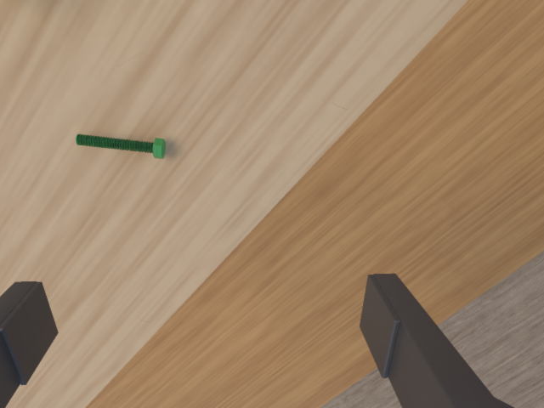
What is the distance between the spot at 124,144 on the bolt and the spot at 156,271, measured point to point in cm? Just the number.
8.1
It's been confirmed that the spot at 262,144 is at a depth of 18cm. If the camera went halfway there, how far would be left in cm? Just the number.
9
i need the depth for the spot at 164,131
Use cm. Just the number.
17.1
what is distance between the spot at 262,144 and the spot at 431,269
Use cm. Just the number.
13.5
